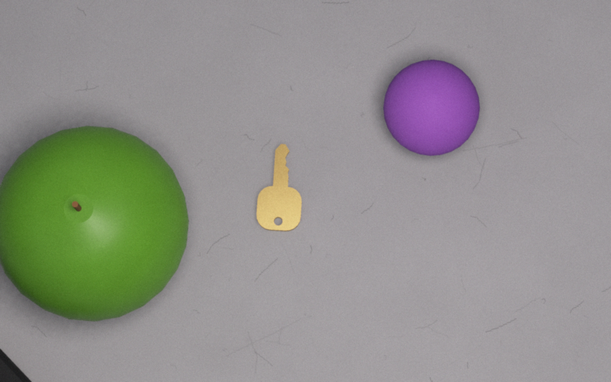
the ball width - 4.2 centimeters.
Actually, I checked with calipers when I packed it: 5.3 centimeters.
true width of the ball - 5.3 centimeters.
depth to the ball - 88.8 centimeters.
